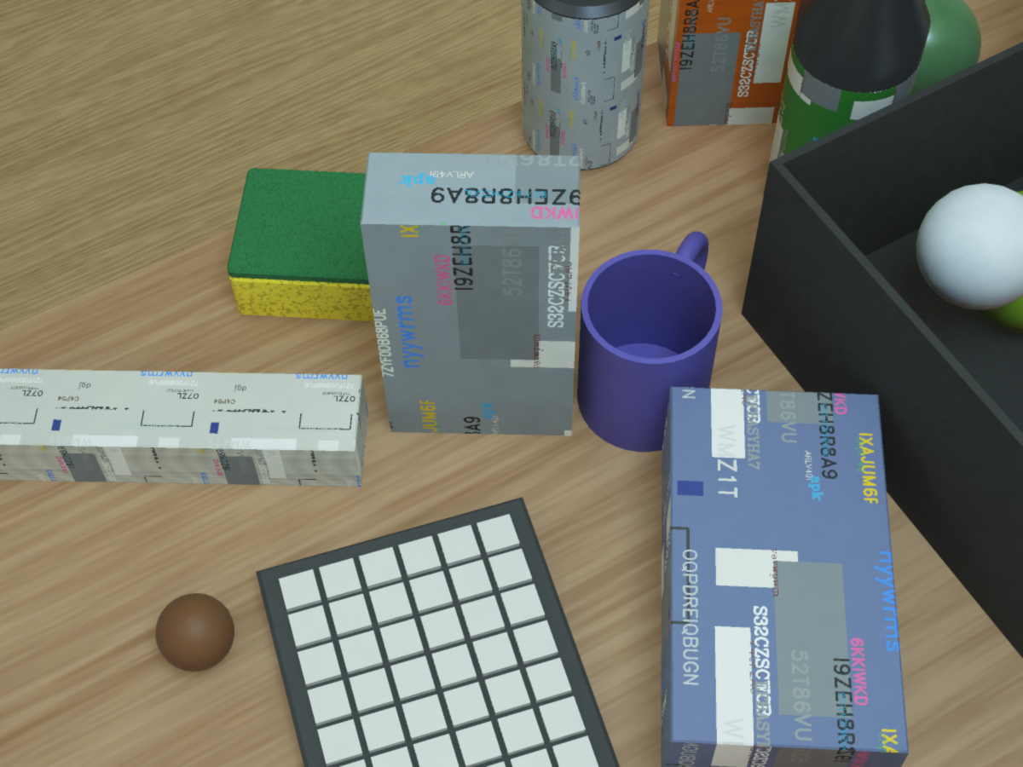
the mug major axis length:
10 centimeters.
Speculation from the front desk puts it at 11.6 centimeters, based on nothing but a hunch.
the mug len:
10 centimeters.
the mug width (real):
6.3 centimeters.
